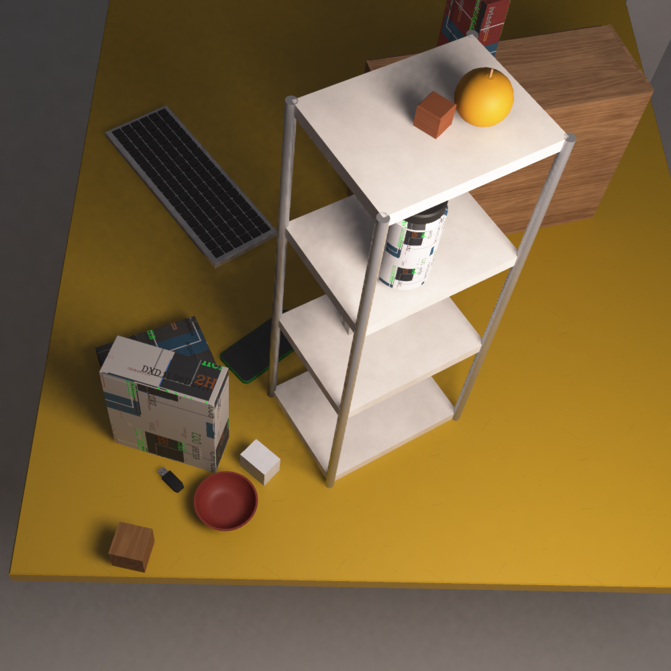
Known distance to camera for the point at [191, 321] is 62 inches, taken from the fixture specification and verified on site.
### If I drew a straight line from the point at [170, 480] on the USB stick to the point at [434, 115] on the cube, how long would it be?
29 inches

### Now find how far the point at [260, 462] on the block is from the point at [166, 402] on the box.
8 inches

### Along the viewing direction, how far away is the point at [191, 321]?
62 inches

